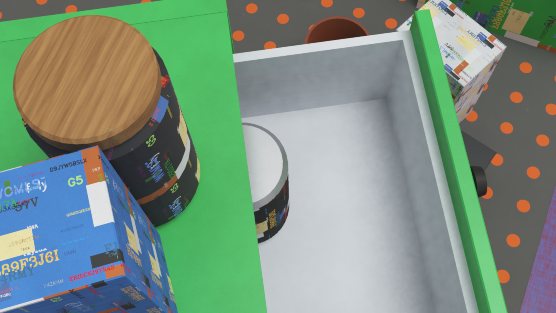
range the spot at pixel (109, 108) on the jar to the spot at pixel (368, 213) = 34.6 cm
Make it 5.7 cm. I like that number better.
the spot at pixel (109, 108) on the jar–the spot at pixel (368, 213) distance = 34.6 cm
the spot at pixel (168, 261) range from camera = 46.9 cm
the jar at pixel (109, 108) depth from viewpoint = 34.4 cm
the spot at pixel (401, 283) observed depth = 61.5 cm
